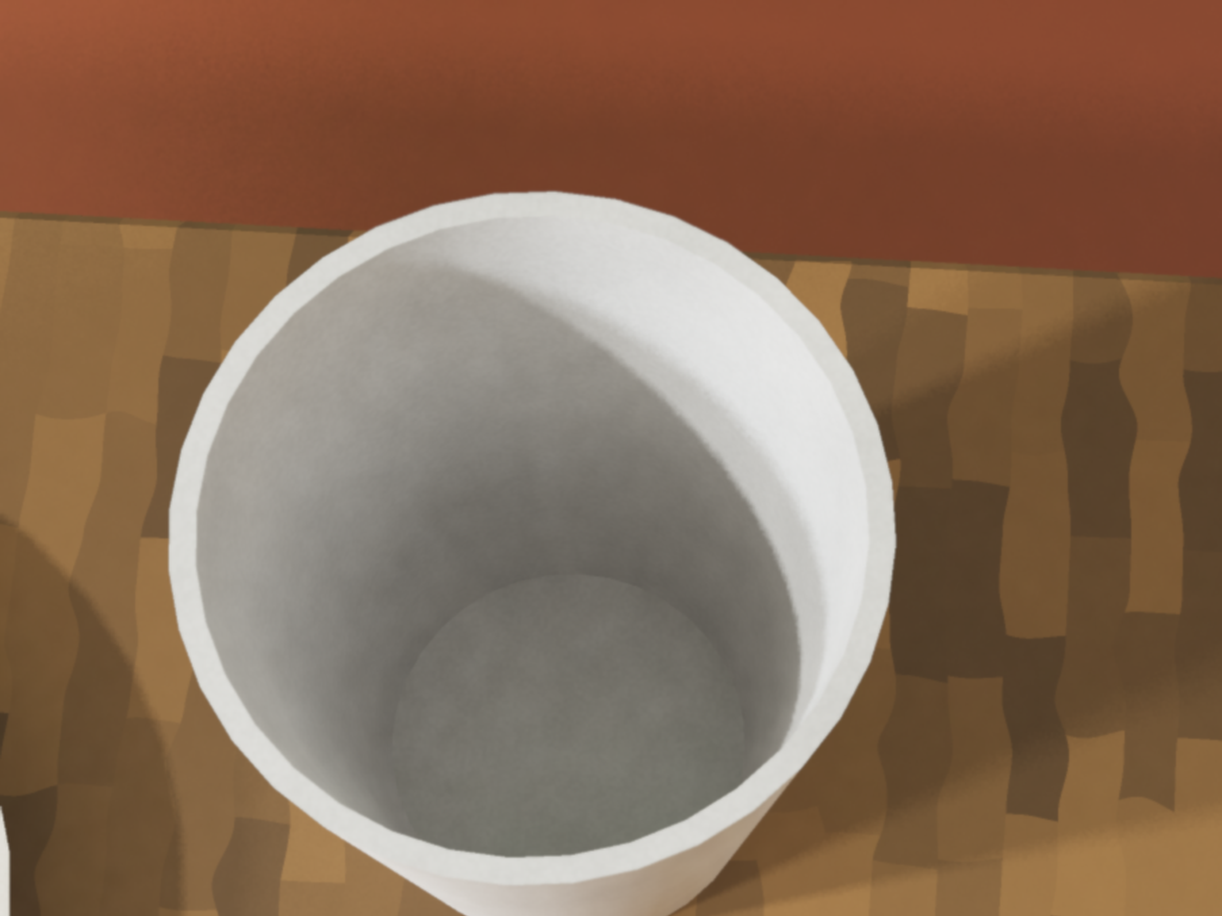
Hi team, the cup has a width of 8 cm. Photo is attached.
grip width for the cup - 8 cm
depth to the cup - 43 cm
